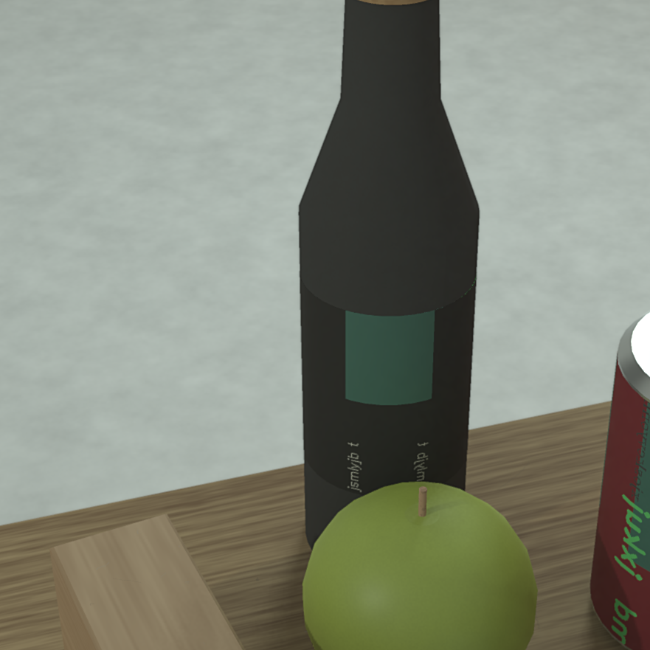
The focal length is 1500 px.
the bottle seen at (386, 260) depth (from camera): 471mm
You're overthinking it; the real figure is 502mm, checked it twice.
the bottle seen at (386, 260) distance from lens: 502mm
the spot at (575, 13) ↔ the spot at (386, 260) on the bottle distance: 2752mm
